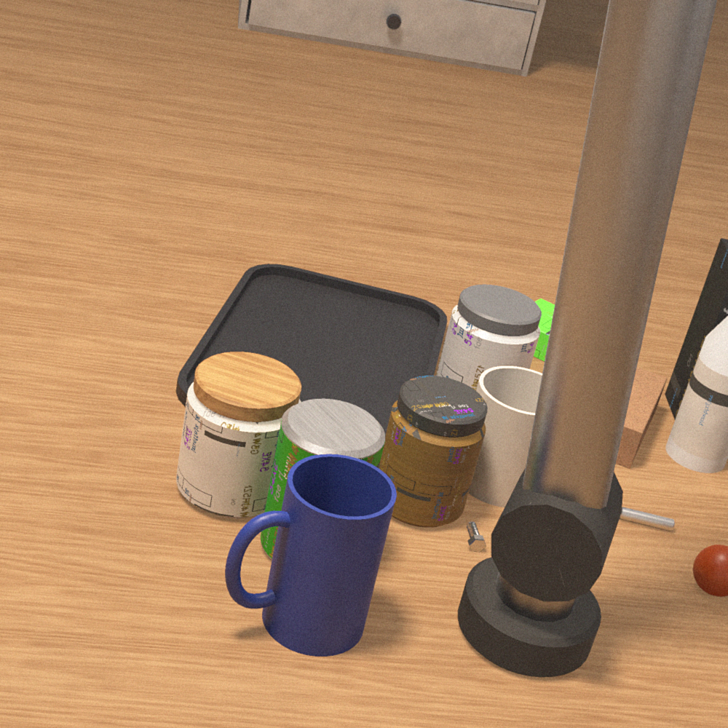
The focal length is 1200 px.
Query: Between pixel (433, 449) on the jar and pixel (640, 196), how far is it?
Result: approx. 294 mm
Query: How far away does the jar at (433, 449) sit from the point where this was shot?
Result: approx. 901 mm
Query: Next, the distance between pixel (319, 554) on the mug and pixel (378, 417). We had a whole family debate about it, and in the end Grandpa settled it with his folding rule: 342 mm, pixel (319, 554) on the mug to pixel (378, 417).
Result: 342 mm
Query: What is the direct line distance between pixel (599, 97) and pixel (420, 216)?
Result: approx. 898 mm
